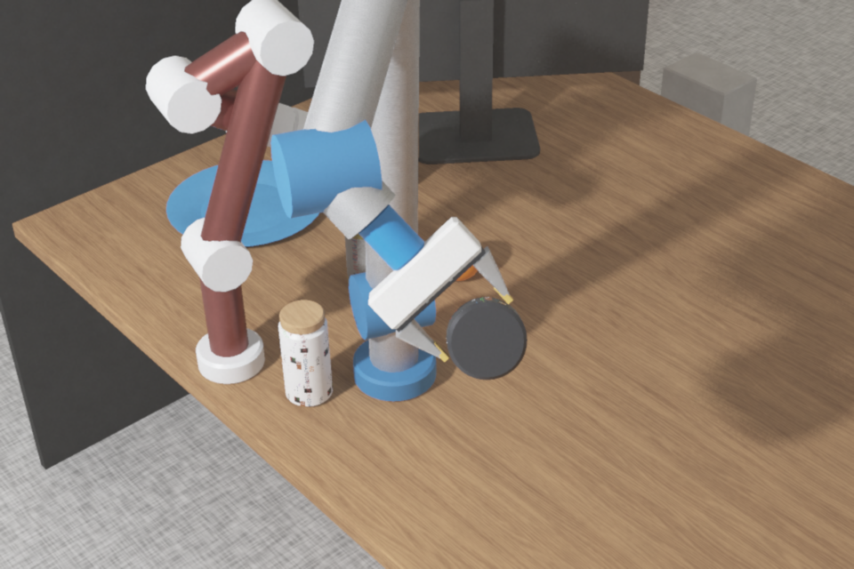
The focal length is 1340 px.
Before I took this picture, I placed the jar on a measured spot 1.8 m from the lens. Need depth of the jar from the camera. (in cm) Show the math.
Distance from the camera = 180.0 cm (as stated)
So the depth is 180.0 cm.
